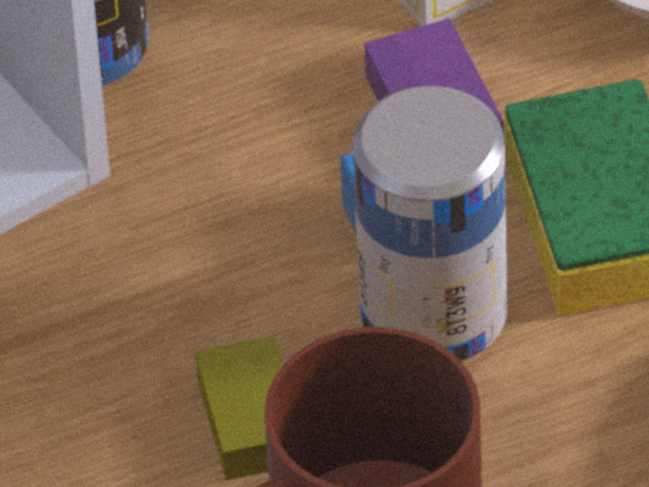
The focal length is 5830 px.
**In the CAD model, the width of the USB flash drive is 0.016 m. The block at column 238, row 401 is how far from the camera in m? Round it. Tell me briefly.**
2.6 m.

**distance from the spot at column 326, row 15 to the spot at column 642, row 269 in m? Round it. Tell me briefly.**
Somewhere around 0.2 m.

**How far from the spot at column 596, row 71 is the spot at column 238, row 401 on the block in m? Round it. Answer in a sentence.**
I get 0.3 m.

